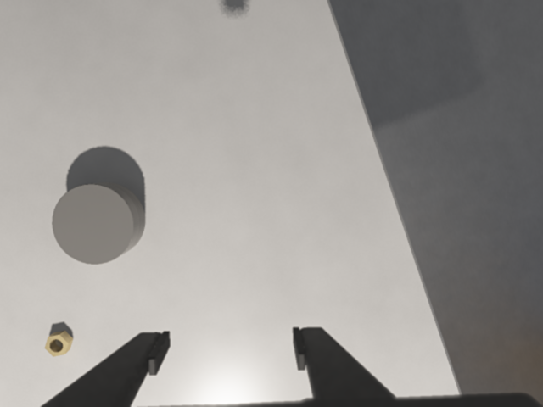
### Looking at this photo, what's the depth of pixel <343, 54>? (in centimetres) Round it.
24

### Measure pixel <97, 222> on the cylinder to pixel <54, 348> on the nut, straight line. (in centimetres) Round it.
9

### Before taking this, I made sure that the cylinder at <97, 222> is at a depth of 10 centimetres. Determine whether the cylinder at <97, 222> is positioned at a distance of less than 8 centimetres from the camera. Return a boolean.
False

